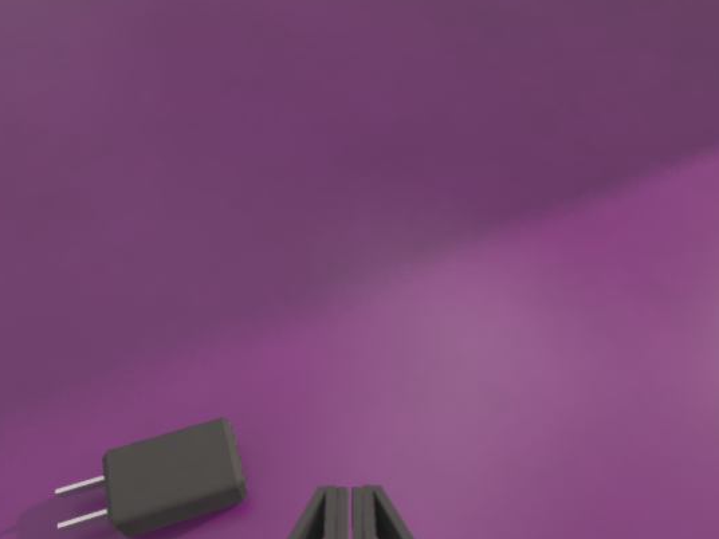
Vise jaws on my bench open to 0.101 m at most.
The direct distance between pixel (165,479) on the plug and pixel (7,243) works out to 0.165 m.
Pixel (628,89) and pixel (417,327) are 0.235 m apart.
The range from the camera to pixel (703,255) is 0.315 m.
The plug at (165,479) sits 0.216 m from the camera.
